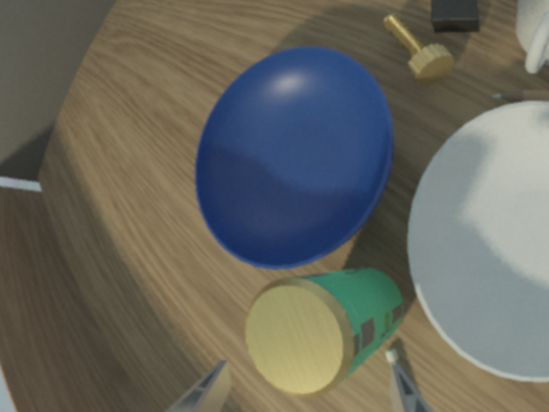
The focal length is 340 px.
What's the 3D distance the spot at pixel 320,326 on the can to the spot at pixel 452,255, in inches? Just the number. 4.9
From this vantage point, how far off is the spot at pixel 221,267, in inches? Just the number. 14
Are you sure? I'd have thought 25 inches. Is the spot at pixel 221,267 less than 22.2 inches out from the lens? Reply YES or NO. YES
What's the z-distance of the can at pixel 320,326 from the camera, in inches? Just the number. 6.1
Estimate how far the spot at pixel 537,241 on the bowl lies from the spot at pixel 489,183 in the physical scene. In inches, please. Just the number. 2.3
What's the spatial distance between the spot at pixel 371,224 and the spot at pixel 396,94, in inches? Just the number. 4.6
